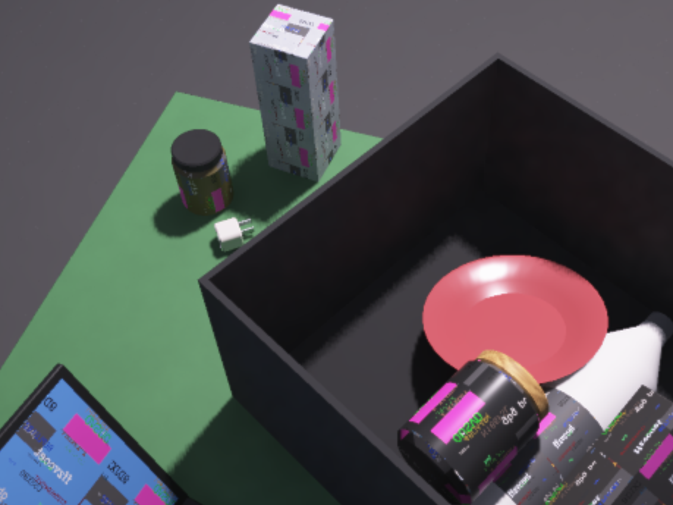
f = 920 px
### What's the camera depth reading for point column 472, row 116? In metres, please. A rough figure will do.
0.98 meters

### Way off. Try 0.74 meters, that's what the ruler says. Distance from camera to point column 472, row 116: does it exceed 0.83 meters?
no

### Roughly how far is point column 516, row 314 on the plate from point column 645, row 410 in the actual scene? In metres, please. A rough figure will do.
0.19 meters

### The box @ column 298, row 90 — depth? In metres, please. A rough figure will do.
0.77 meters

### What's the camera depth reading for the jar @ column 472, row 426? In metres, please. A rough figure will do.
0.58 meters

